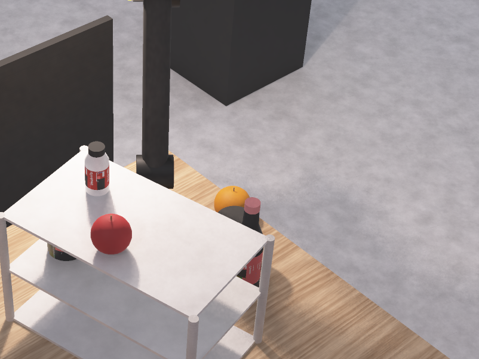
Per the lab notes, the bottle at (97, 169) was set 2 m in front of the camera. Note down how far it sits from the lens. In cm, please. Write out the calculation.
Distance from the camera: about 200.0 cm (given)
Answer: 200.0 cm
